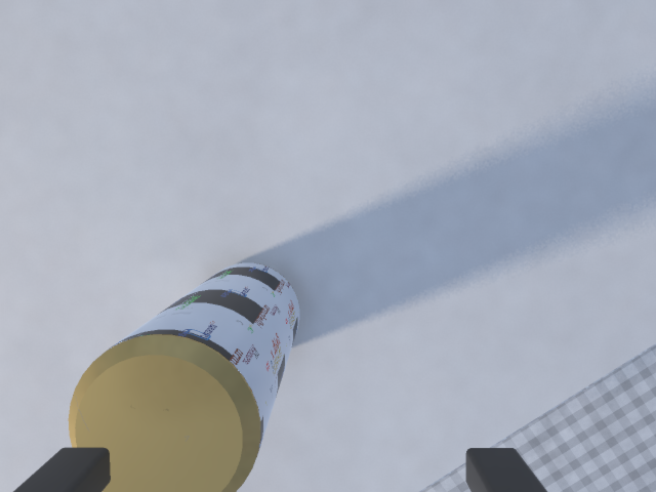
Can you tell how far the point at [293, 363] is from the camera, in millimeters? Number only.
270
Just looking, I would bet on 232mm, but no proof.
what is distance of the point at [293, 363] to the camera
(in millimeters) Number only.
270
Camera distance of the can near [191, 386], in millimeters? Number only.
132
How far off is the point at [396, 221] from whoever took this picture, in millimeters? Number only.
259
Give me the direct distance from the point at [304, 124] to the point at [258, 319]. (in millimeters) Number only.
116
